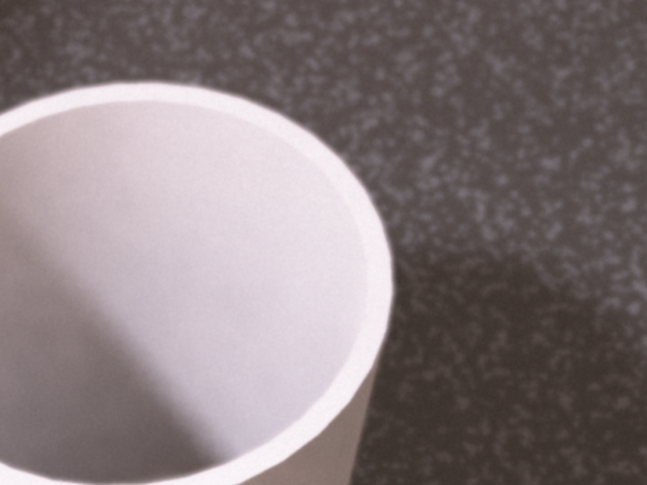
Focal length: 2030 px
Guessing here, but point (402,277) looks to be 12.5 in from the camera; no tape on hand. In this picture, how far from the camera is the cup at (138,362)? 12.3 in, roughly.
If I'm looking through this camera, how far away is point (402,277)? Somewhere near 14.2 in.
